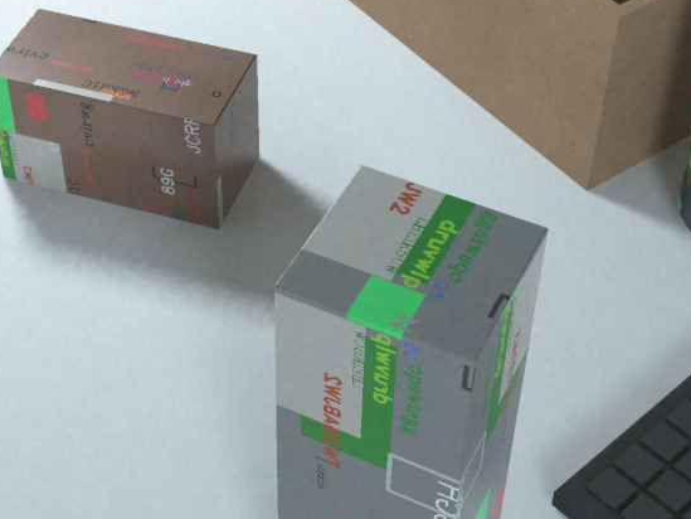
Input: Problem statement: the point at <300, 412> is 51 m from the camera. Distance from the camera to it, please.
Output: It looks closer to 51 centimeters, so I'd double-check that 51 m.
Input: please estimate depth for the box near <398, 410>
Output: The depth is 48.3 centimeters.
